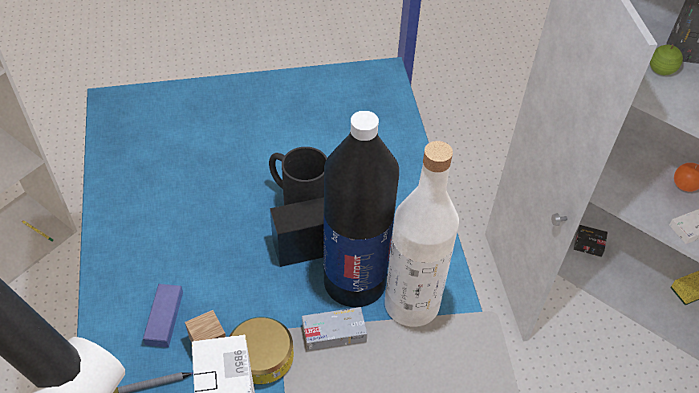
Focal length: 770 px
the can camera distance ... 98 cm
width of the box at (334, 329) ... 5 cm
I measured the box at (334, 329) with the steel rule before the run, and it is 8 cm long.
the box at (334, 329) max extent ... 8 cm
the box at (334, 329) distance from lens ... 100 cm
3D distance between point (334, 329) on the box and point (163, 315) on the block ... 23 cm
